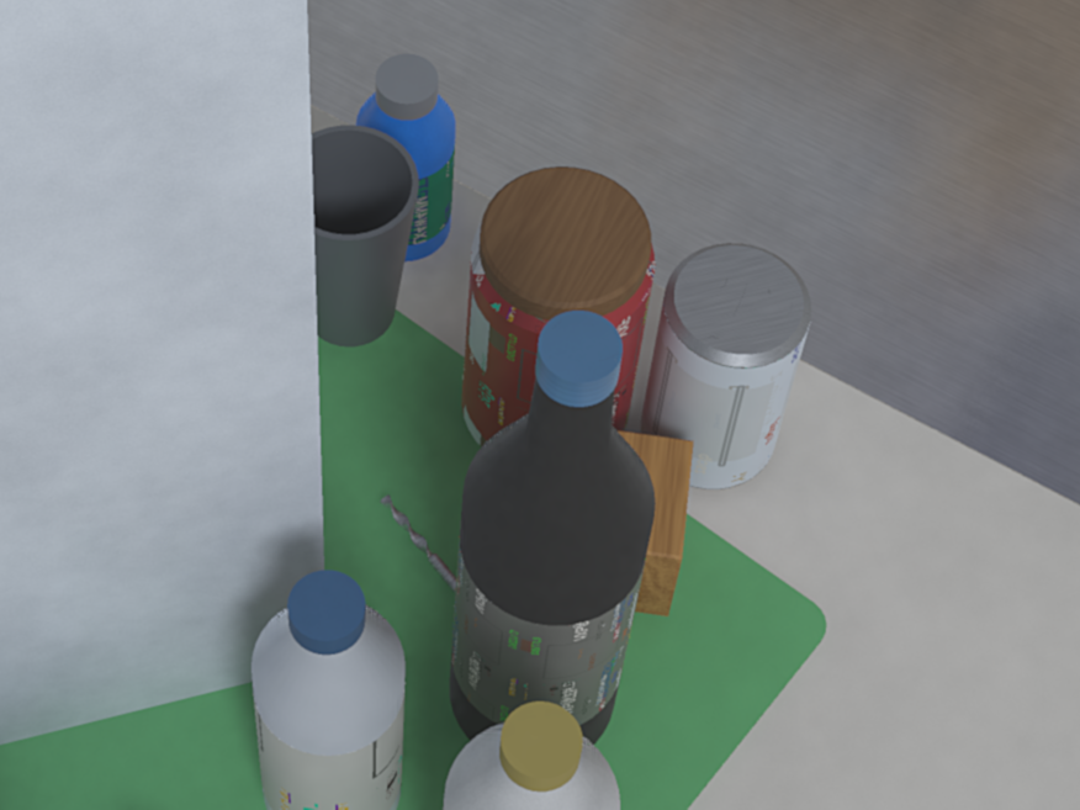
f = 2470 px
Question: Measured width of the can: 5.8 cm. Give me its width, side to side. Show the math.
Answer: Actual size ≈ 5.8 cm (from the question)
There's nothing to calculate: the width is 5.8 cm.
